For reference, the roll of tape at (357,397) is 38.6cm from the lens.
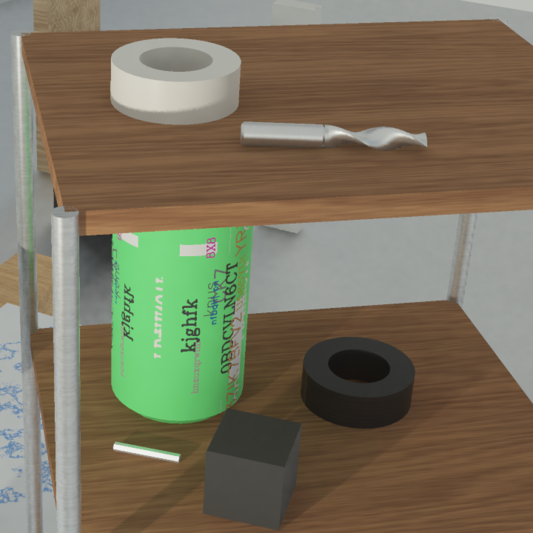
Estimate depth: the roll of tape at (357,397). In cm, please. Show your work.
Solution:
Distance ~ 38.6 cm (from the question)
So the depth is 38.6 cm.
